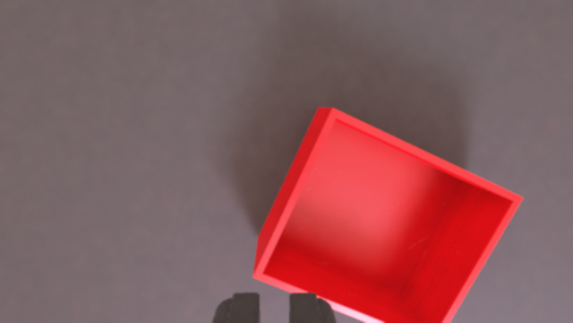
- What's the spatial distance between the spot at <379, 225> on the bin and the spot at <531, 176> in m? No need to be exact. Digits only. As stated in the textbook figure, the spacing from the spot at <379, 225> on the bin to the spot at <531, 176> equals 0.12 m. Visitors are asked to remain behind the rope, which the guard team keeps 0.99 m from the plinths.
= 0.12
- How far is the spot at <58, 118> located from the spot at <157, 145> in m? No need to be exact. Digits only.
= 0.07
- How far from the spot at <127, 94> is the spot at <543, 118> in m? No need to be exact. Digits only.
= 0.3
